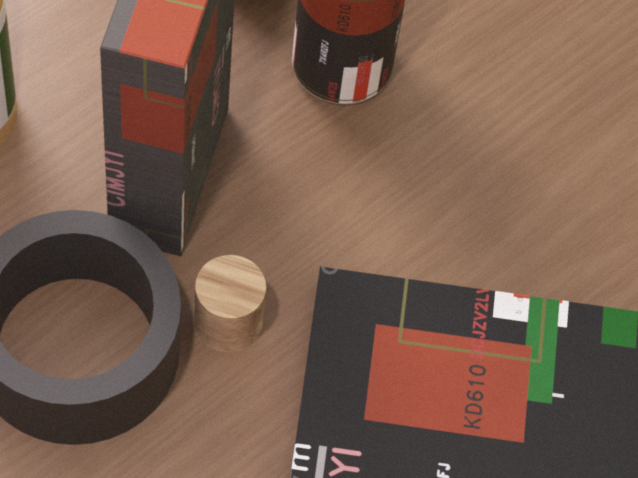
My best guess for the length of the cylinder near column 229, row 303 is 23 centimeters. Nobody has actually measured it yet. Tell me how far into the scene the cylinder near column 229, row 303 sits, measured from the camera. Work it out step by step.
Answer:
Actual size: about 4.9 cm
Edges: (224, 351), (233, 255)
Size in pixels = sqrt((233 - 224)^2 + (351 - 255)^2) = 96 px
Focal length: about 2090 px
Depth = focal length * actual size / size in pixels = 2090 * 4.9 / 96 = 106.7 cm
